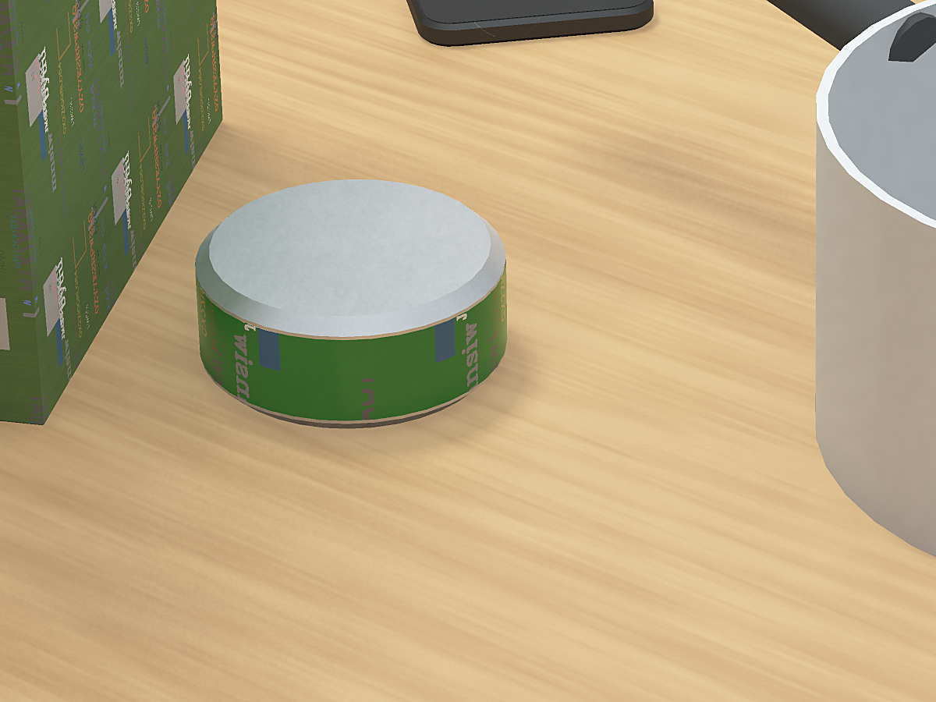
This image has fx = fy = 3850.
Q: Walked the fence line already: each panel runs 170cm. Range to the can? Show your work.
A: Real size ≈ 8.4 cm
Endpoints: (197, 307), (506, 300)
Apparent size = √((506 − 197)² + (307 − 300)²) = 309 px
Depth = focal length × real size / apparent size = 3850 × 8.4 / 309 = 104.7 cm
